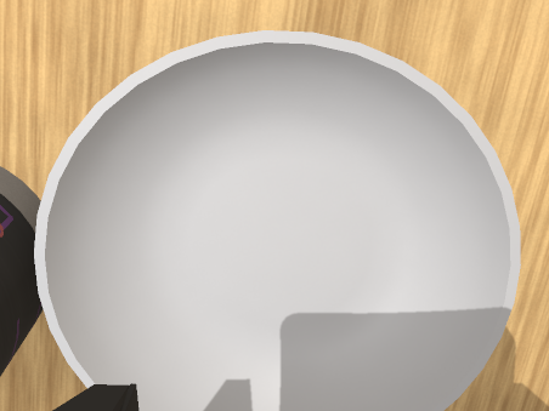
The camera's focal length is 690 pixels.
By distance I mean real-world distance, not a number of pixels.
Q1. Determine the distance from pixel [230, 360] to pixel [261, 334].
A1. about 0.6 inches

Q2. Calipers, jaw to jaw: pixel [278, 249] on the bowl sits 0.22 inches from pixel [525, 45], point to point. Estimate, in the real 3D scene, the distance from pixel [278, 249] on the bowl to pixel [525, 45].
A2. About 3.8 inches, going by the photo. Is 0.22 inches a typo?

